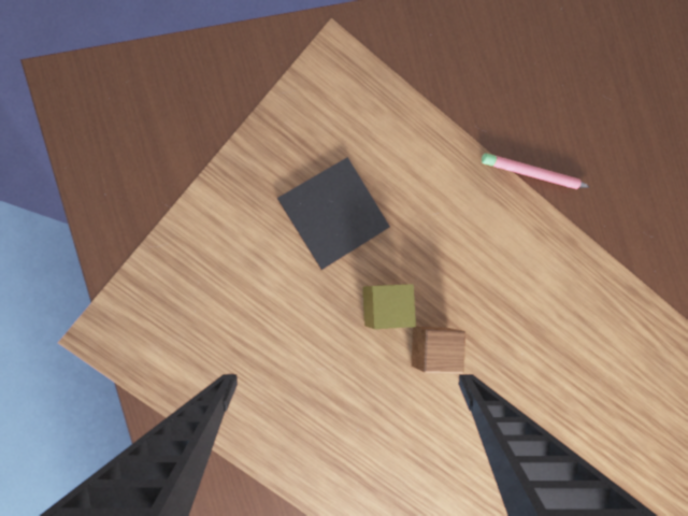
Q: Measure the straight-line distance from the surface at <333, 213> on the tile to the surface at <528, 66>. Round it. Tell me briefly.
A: Looks like 27 cm.
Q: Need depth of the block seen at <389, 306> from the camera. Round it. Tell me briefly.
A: 42 cm or so.
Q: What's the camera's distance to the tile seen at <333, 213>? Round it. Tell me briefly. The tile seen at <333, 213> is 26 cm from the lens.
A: 26 cm from the camera.
